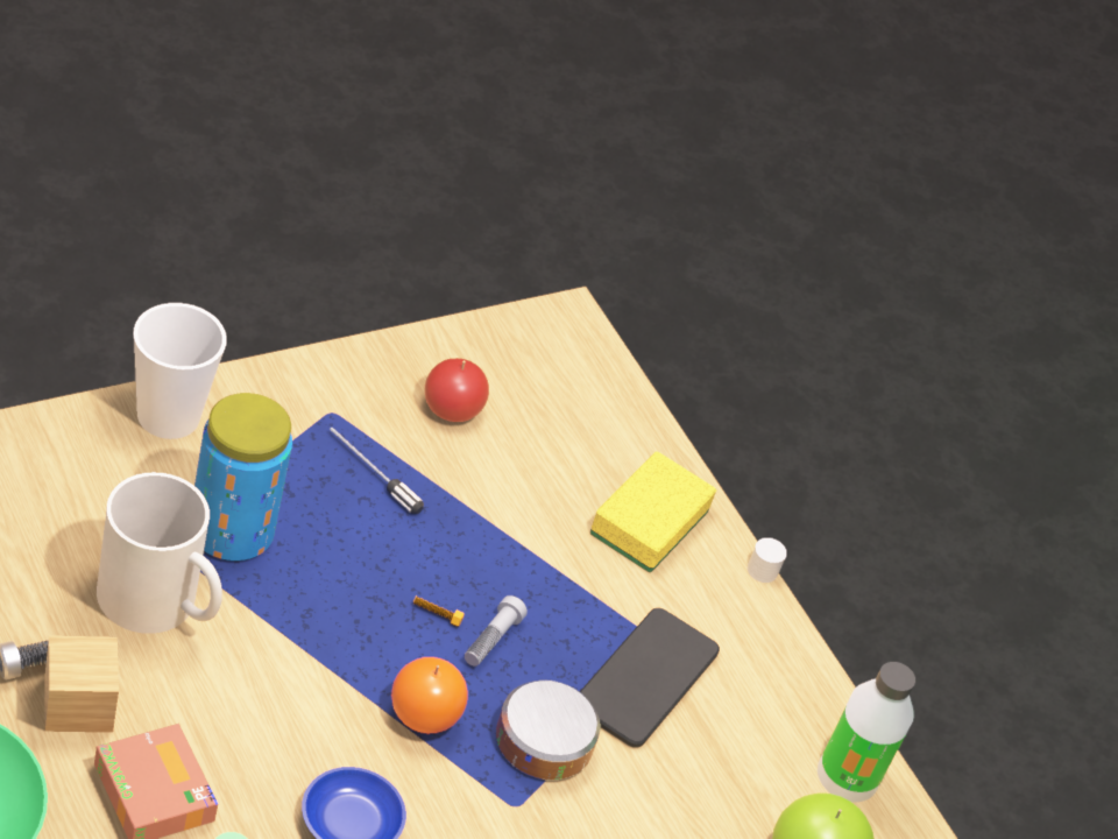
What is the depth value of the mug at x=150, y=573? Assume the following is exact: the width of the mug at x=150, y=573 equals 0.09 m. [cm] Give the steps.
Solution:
Actual size: about 9.0 cm, as given
Edge pixels: (100, 561), (204, 544)
Size in the image = sqrt((204 - 100)^2 + (561 - 544)^2) = 105 px
Focal length: about 2560 px
Distance from the camera = focal length * actual size / size in the image = 2560 * 9.0 / 105 = 219.4 cm
